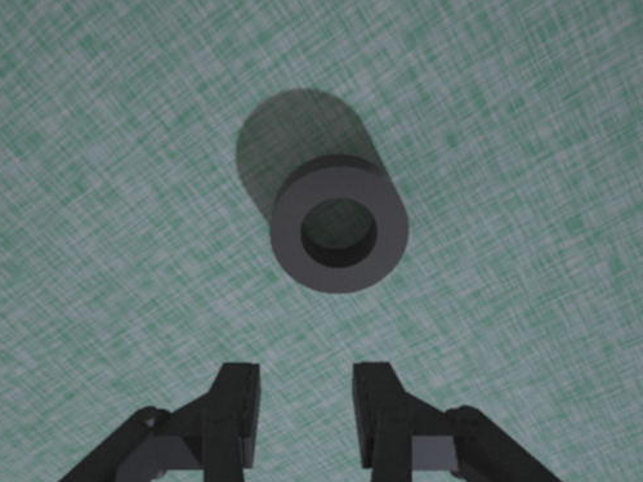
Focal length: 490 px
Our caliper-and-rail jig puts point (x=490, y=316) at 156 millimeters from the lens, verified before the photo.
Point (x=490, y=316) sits 156 millimeters from the camera.
